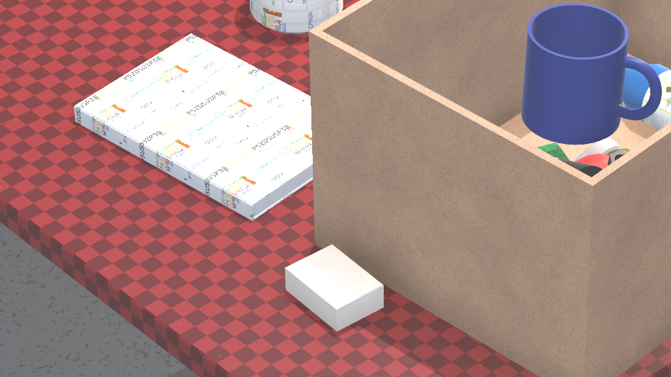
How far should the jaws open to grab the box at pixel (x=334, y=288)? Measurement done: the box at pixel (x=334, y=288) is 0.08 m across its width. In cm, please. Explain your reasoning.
Physical size = 8.0 cm (given)
No estimate is needed, so the answer is 8.0 cm.
